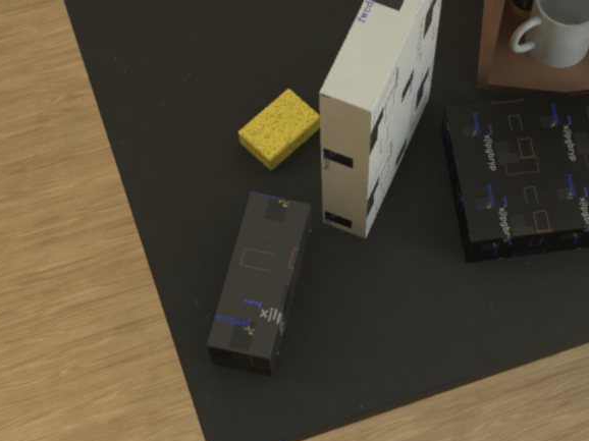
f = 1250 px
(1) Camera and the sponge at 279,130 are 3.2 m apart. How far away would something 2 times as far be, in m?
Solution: 6.4
